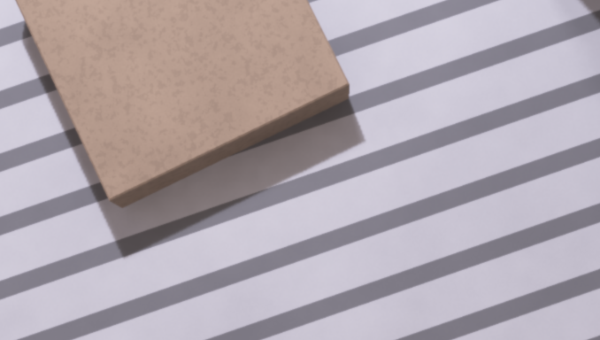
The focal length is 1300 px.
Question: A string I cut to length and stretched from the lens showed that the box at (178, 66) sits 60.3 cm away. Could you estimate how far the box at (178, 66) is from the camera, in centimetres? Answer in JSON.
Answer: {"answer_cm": 60.3}

